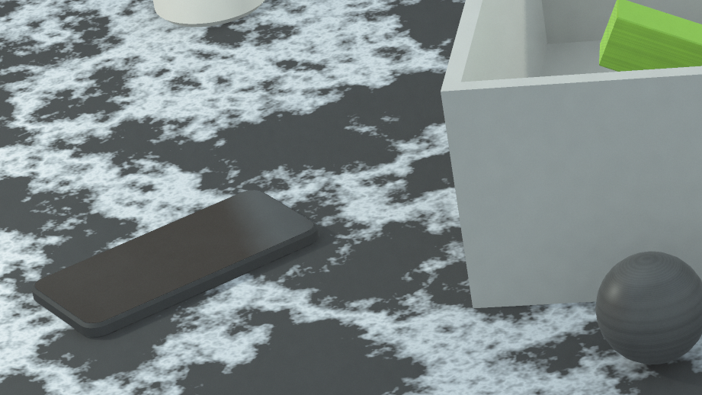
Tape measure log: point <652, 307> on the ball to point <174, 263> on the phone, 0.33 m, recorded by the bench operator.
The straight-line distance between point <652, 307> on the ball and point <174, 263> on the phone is 0.33 m.
